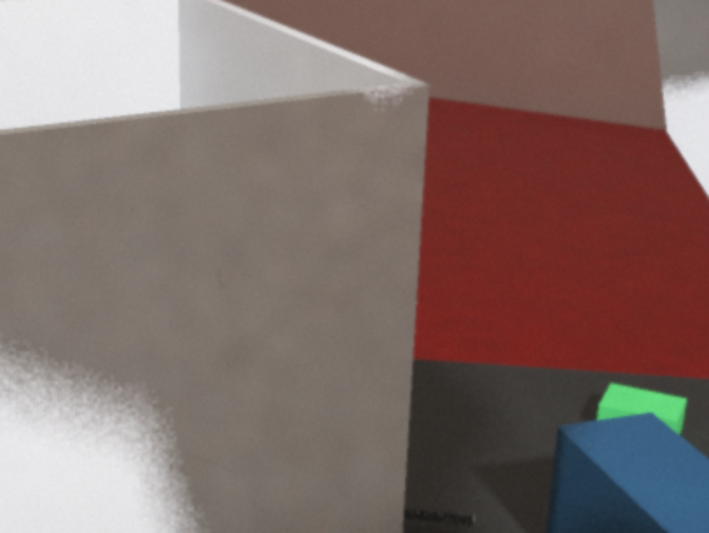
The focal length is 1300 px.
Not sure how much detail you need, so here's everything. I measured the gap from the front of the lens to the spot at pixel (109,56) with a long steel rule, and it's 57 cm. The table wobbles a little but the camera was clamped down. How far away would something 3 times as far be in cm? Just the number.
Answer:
171
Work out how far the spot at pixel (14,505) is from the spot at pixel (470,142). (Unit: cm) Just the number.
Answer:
341.8
